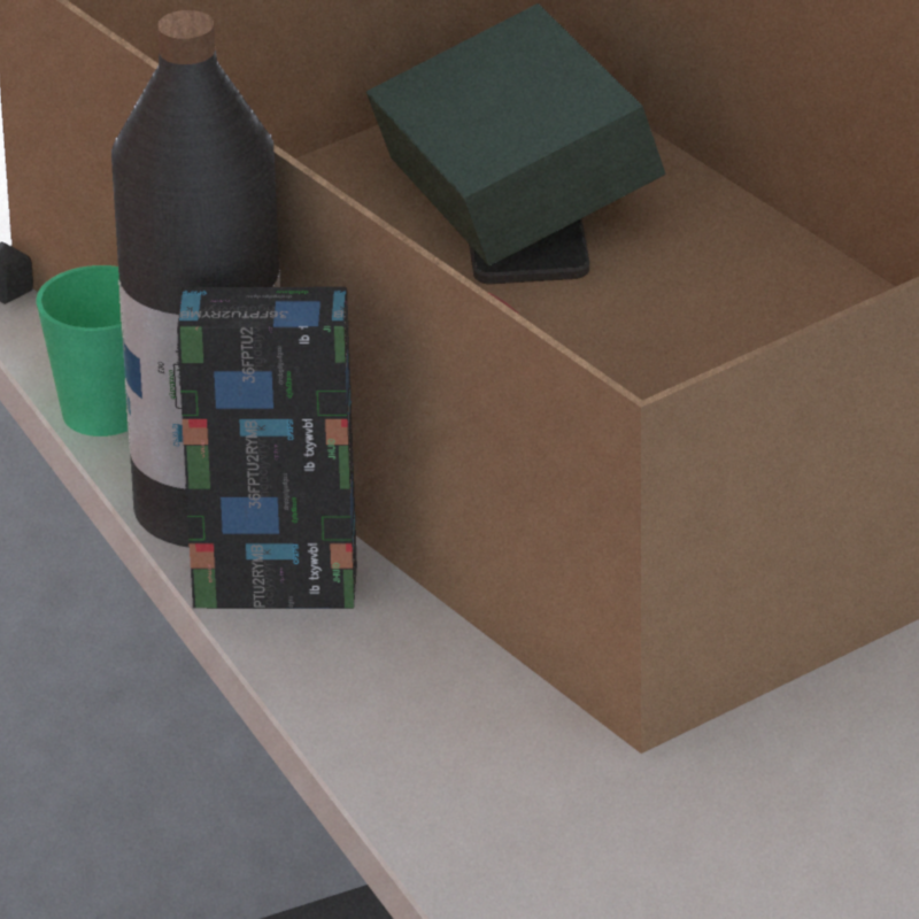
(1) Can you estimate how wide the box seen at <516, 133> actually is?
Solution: 0.14m
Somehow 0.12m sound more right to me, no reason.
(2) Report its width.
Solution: 0.14m
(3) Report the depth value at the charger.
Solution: 3.32m
